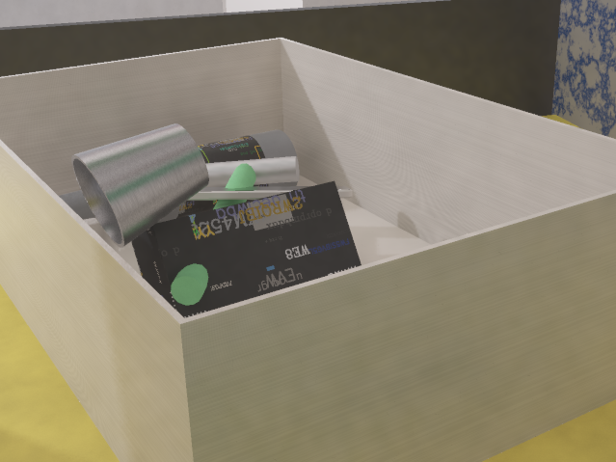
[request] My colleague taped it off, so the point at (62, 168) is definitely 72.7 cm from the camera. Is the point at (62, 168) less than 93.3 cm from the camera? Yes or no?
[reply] yes
